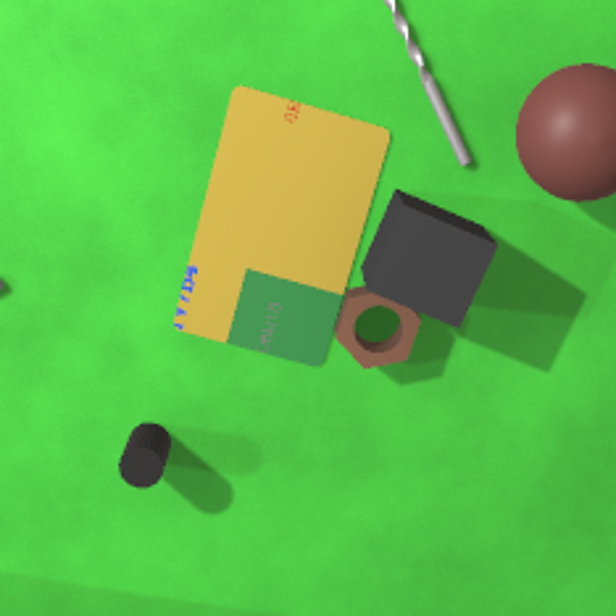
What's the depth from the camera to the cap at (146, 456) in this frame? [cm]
The camera sees the cap at (146, 456) at a depth of 39.2cm.
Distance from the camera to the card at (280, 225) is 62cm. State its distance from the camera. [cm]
The camera is separated from the card at (280, 225) by 62cm.
